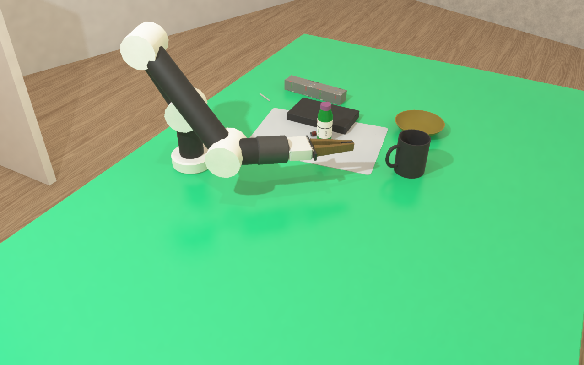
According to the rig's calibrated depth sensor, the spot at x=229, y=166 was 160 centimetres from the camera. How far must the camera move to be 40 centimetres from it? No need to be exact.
120 centimetres

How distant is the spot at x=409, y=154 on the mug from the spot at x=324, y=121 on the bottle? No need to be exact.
36 centimetres

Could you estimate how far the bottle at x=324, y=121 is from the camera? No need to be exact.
194 centimetres

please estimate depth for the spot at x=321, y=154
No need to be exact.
170 centimetres

